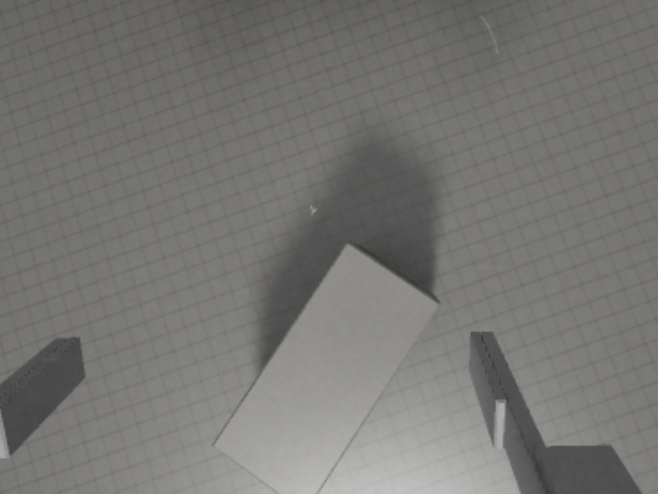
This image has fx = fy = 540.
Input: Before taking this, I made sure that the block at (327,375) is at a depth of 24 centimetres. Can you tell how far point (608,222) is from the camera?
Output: 28.8 centimetres.
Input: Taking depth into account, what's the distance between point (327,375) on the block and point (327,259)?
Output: It comes to 8.6 centimetres.
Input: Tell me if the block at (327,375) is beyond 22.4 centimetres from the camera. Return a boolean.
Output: True
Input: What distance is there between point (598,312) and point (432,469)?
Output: Straight line: 12.6 centimetres.
